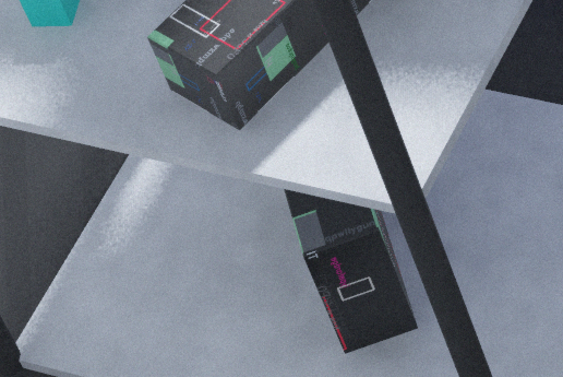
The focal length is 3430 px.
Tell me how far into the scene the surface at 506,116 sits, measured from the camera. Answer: 1.94 metres.
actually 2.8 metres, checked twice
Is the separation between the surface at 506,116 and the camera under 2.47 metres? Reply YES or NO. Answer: NO.
